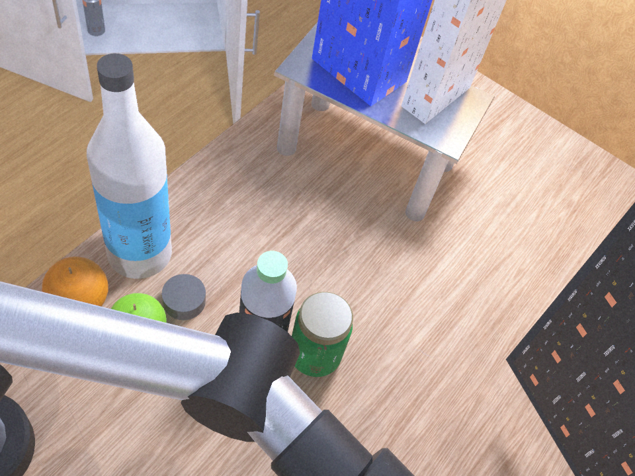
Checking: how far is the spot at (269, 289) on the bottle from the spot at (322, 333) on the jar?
71 mm
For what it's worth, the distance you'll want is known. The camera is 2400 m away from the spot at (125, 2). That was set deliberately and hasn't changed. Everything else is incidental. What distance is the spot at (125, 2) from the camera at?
I think there's been a mix-up: it looks like 2352 mm, not 2400 m.
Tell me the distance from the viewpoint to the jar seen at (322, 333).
750 mm
